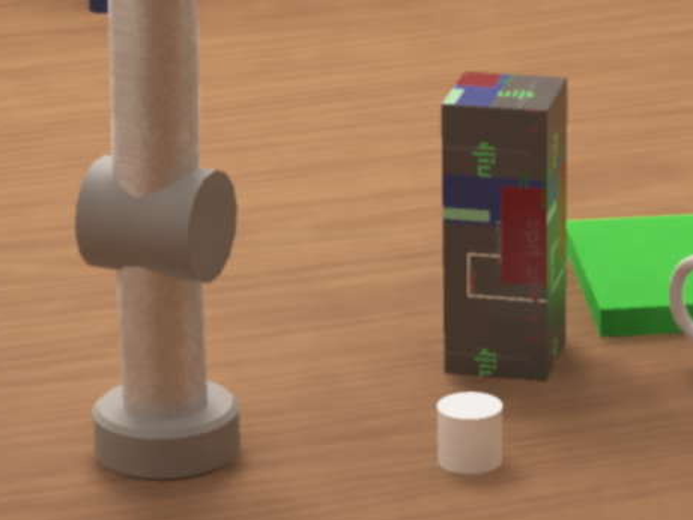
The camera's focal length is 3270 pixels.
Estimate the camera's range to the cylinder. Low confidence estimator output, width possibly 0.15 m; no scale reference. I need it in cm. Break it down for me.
True span ≈ 4.0 cm
Edges: (438, 432), (501, 432)
Apparent span = 501 - 438 = 63 px
Depth = focal length × true span / apparent span = 3270 × 4.0 / 63 = 207.6 cm
